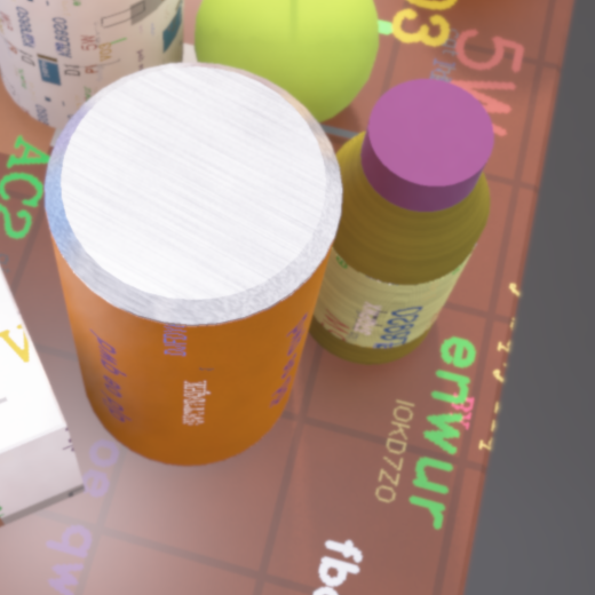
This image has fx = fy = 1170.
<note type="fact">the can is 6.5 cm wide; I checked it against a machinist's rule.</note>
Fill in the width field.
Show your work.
Real size = 6.5 cm (your figure)
No estimate is needed, so the answer is 6.5 cm.
